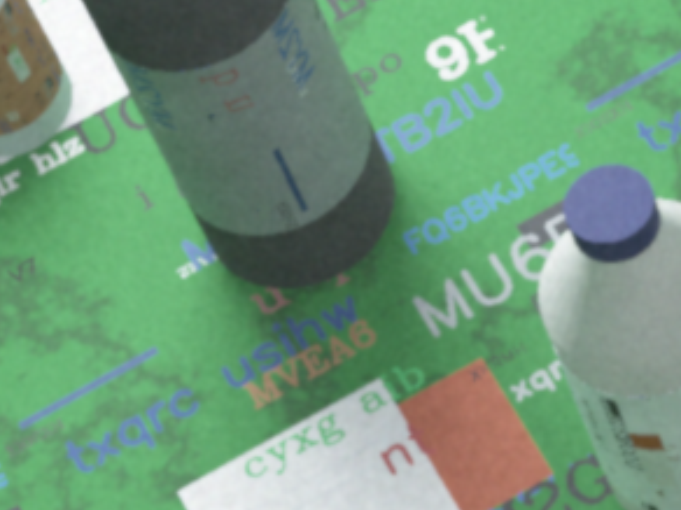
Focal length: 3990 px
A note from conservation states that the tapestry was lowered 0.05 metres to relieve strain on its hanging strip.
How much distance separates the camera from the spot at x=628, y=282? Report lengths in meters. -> 1.3
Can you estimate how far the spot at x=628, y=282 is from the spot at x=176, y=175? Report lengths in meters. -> 0.23
